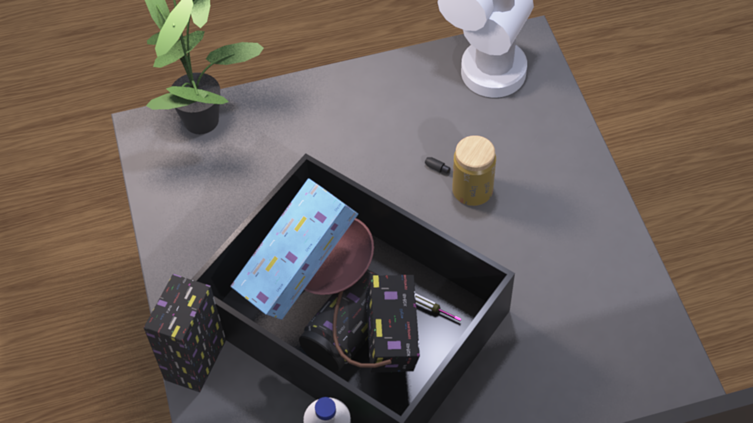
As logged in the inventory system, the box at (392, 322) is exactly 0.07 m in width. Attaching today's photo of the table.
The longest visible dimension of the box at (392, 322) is 0.14 m.
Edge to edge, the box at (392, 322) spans 0.07 m.
